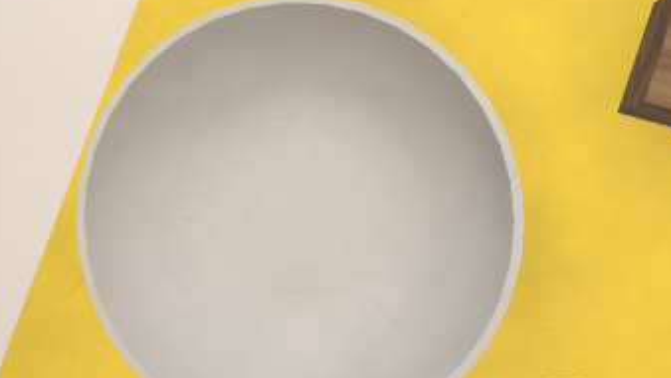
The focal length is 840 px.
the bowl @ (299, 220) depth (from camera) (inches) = 12.6
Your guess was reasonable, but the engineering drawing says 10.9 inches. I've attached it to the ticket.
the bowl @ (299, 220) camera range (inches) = 10.9
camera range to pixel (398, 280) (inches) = 10.7
